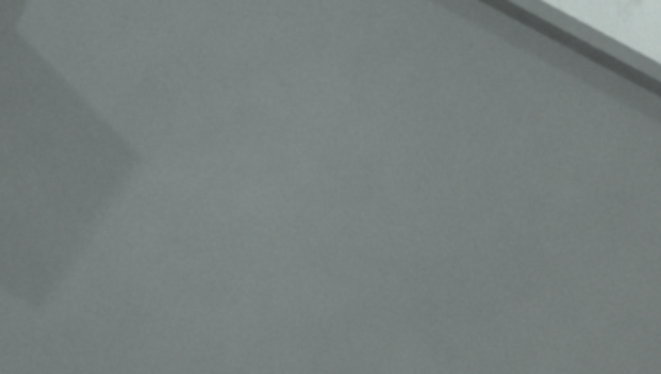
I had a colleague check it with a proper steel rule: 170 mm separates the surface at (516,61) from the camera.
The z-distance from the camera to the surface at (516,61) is 170 mm.
